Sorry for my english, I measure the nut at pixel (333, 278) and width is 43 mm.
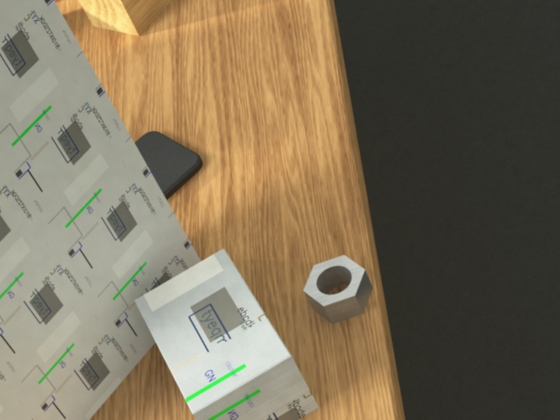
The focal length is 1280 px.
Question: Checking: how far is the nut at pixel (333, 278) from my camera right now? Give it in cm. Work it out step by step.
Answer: True span = 4.3 cm (as stated)
Opposite edges: (308, 300), (369, 278)
Span in the image = sqrt((369 - 308)**2 + (300 - 278)**2) = 65 px
Distance = focal length * true span / span in the image = 1280 * 4.3 / 65 = 84.7 cm
